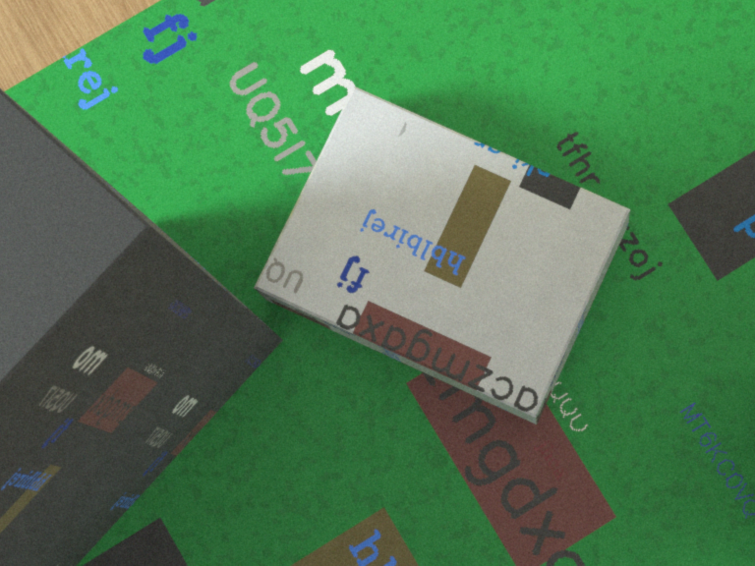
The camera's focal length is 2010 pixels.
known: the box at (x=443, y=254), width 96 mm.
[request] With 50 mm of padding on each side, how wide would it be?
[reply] 196 mm
